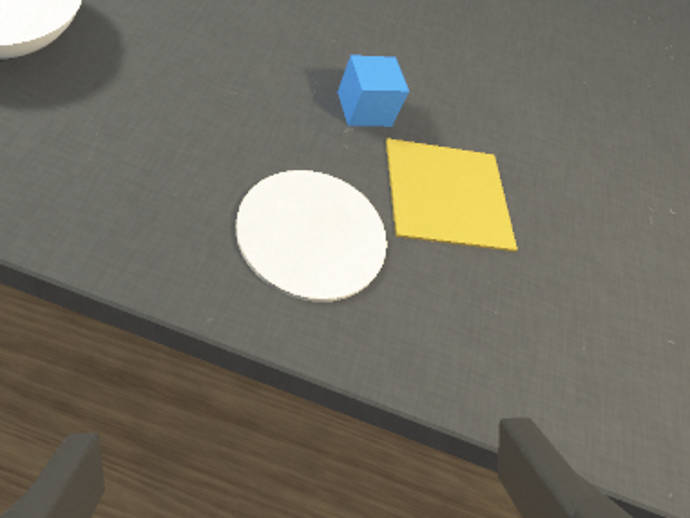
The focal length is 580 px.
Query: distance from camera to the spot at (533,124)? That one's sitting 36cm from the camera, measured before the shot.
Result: 36cm
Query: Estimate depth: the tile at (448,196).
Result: 30.7cm
